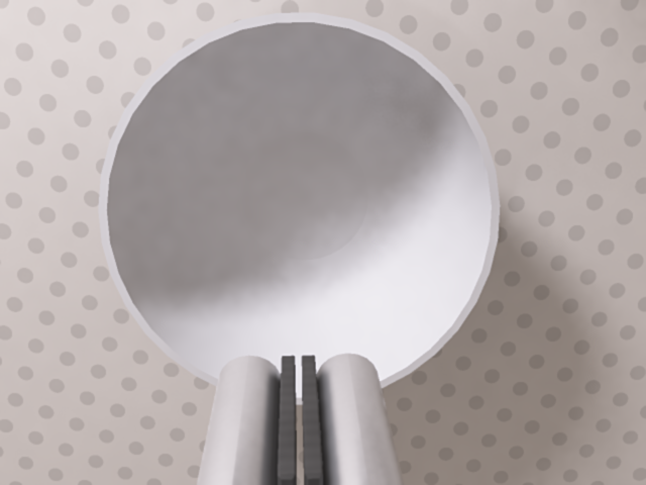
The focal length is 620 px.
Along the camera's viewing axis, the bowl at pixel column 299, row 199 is 273 millimetres out.
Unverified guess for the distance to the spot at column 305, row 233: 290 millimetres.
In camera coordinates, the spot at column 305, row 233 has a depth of 277 millimetres.
